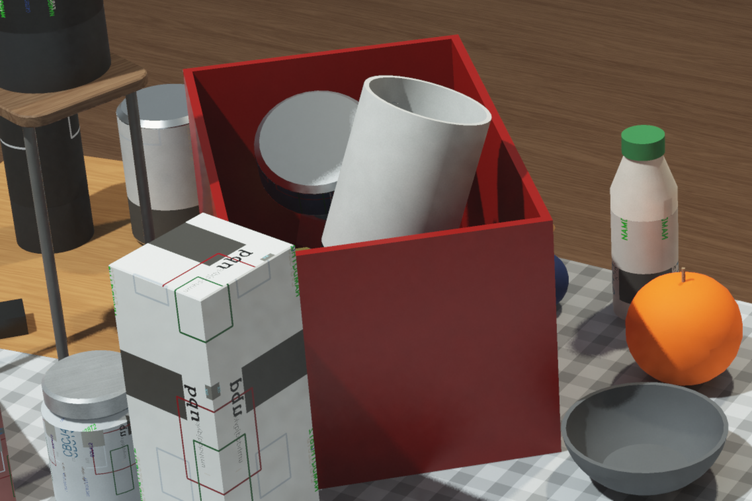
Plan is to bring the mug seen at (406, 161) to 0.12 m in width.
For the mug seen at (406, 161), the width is 0.08 m.
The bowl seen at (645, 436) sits 1.52 m from the camera.
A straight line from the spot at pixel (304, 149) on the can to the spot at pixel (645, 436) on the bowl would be 0.3 m long.
